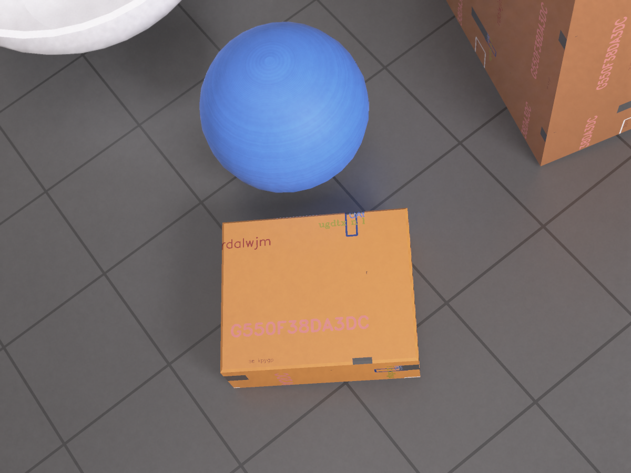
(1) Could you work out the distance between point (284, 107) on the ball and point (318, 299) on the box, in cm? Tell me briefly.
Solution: Somewhere around 6.1 cm.
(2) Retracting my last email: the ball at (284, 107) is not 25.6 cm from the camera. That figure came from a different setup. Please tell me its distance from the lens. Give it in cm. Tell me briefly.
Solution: About 27.8 cm from the camera.
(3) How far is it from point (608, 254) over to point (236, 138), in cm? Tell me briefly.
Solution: My estimate is 12.8 cm.
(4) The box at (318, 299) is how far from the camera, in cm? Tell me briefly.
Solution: The camera is 28.5 cm from the box at (318, 299).
